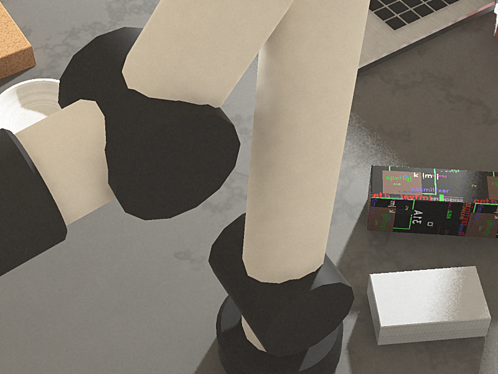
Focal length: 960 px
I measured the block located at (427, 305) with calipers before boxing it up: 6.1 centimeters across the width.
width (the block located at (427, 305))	6.1 centimeters
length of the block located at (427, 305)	9.8 centimeters
